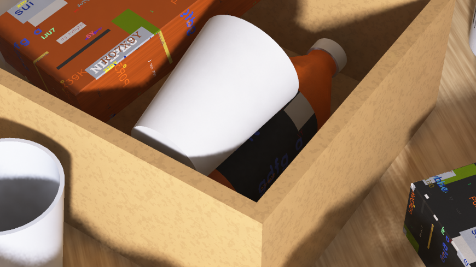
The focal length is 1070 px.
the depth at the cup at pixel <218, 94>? 68.7 cm
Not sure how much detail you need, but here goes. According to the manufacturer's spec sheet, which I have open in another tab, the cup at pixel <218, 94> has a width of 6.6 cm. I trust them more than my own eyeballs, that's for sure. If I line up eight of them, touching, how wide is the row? 52.8 cm
